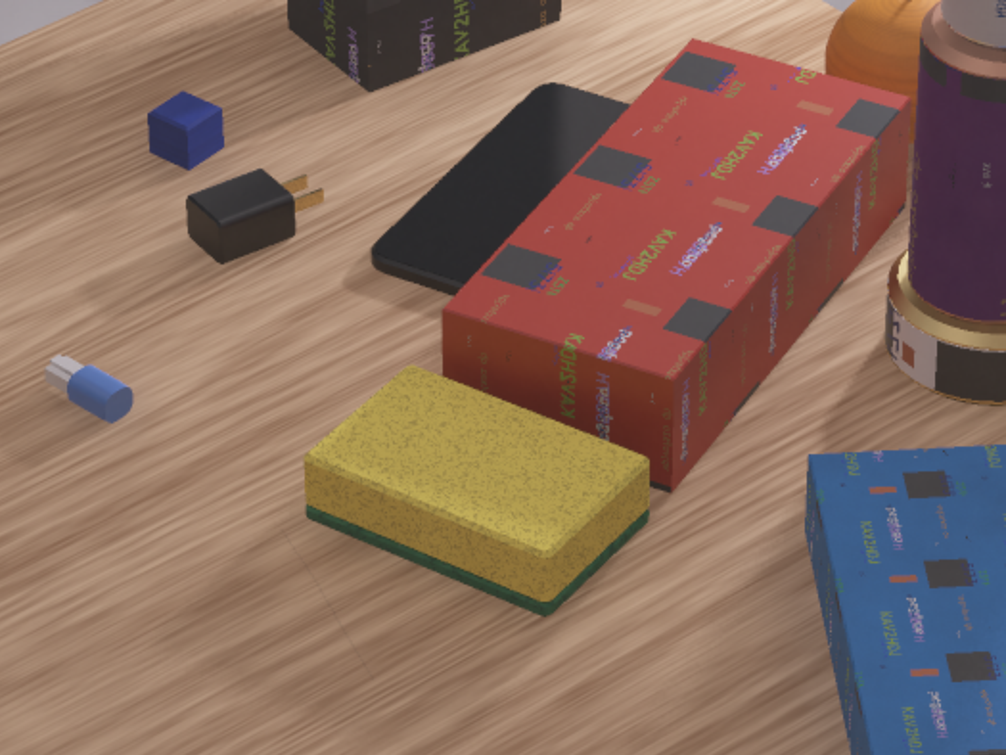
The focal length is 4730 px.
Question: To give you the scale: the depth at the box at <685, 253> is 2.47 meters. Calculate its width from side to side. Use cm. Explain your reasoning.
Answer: Depth = 247.0 cm (as stated)
Opposite edges: (582, 159), (798, 336)
Size in pixels = sqrt((798 - 582)^2 + (336 - 159)^2) = 279 px
True size = depth * size in pixels / focal length = 247.0 * 279 / 4730 = 14.6 cm
